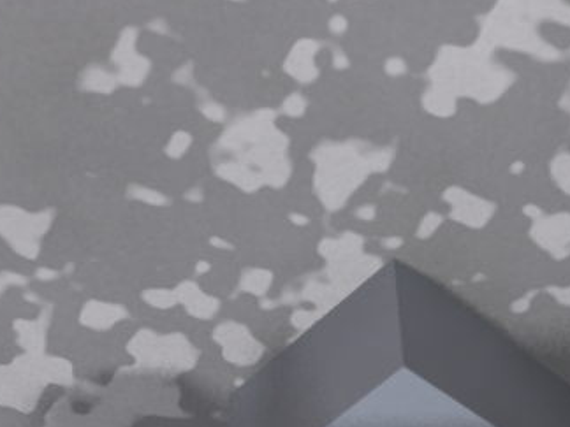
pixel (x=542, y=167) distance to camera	6.2 in
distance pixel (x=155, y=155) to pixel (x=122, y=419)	2 in
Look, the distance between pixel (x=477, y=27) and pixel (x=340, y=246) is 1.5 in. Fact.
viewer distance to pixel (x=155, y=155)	6.2 in
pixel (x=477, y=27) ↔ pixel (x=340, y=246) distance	1.5 in
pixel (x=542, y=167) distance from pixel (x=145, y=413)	2.9 in
